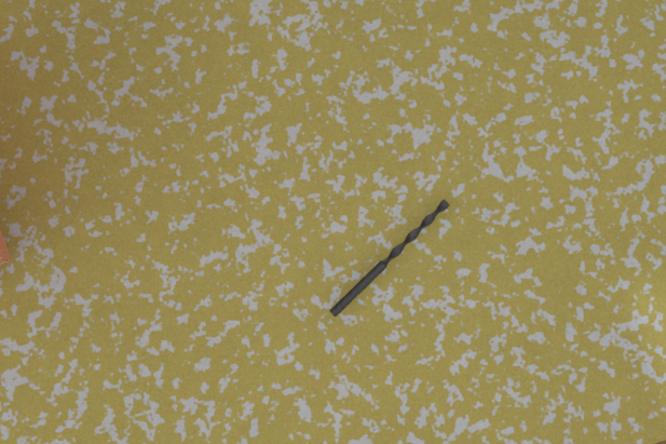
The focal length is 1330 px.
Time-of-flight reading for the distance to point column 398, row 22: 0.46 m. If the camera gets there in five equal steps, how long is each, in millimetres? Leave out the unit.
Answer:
92
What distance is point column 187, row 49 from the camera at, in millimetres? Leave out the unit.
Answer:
460
